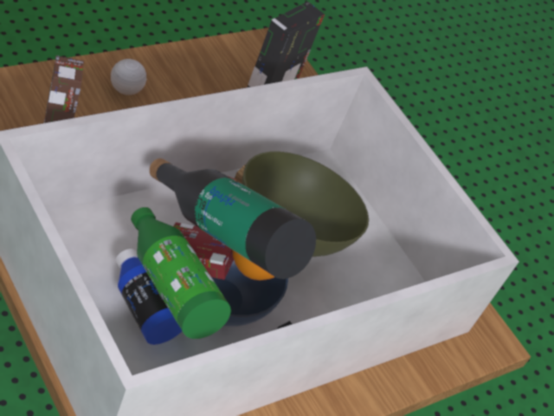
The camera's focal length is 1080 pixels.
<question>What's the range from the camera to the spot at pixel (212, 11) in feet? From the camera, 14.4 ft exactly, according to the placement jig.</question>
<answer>14.4 ft</answer>
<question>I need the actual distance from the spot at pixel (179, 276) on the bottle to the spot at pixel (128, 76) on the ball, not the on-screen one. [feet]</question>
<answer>2.1 ft</answer>
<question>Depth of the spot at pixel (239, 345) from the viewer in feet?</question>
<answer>5.2 ft</answer>
